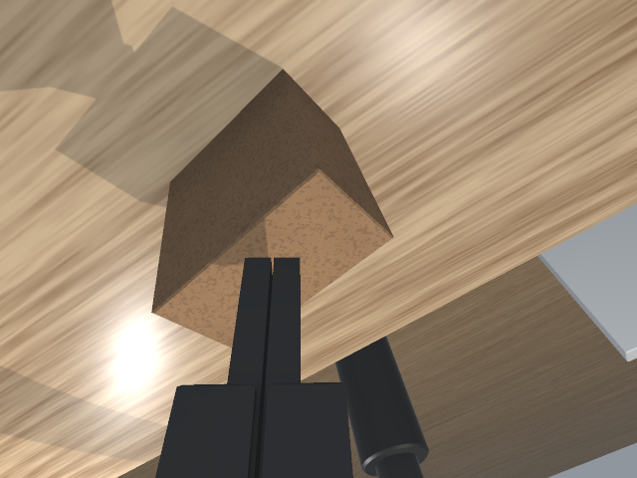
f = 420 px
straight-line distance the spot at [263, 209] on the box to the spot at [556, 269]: 140.6cm.
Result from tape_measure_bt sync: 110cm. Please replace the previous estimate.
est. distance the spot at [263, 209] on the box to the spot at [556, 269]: 110cm.
